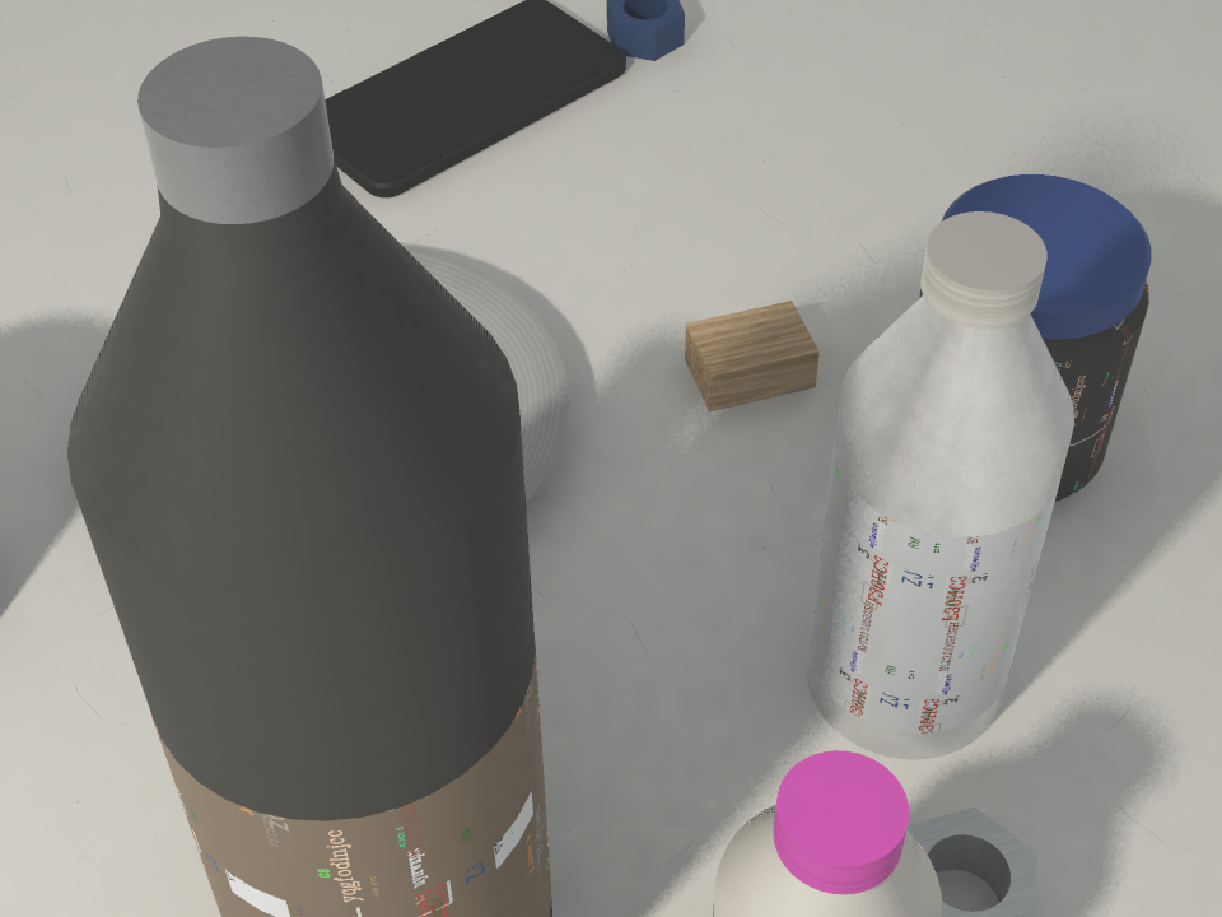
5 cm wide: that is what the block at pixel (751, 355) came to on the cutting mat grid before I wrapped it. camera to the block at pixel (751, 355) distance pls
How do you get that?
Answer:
Physical size ≈ 5.0 cm (given)
Opposite edges: (690, 369), (814, 341)
Apparent size = √((814 − 690)² + (369 − 341)²) = 127 px
Focal length ≈ 1820 px
Distance = focal length × physical size / apparent size = 1820 × 5.0 / 127 = 71.7 cm
